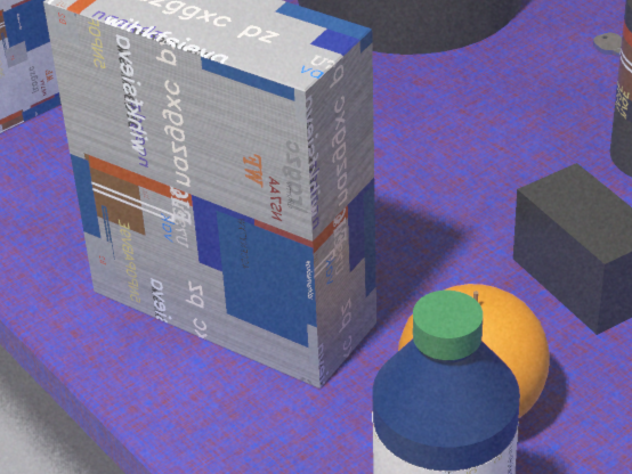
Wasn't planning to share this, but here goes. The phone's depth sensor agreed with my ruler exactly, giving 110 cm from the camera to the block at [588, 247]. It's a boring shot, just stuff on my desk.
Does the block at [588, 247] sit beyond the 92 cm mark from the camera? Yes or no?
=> Yes.
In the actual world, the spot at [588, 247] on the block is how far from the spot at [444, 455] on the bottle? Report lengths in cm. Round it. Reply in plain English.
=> 28 cm
